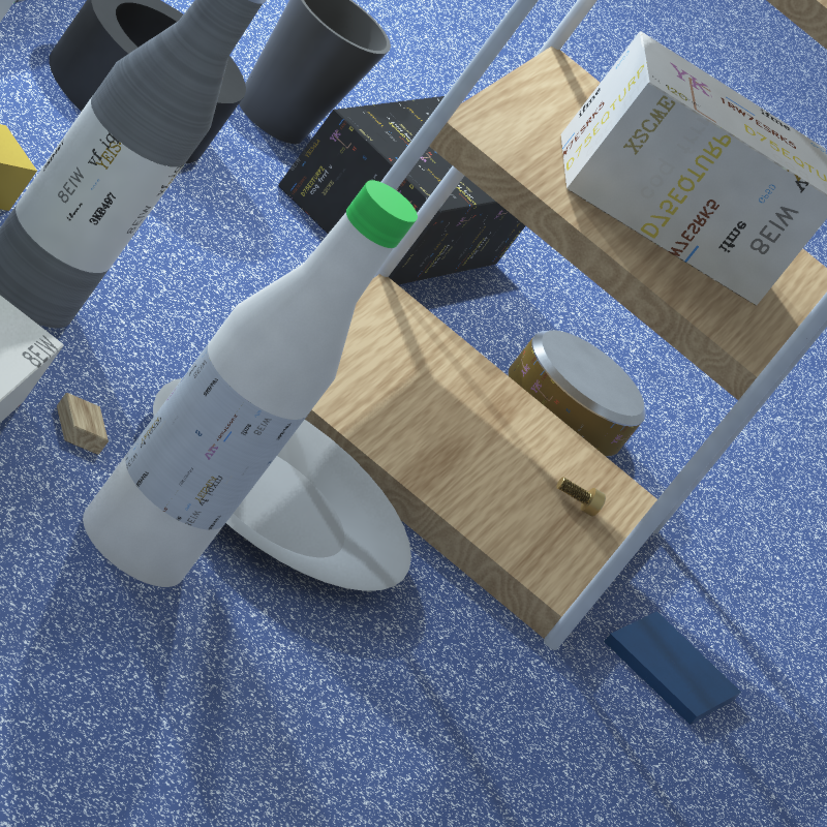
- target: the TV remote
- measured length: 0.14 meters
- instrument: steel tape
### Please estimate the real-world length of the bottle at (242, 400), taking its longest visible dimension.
0.24 meters

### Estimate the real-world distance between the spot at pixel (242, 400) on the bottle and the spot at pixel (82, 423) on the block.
0.15 meters

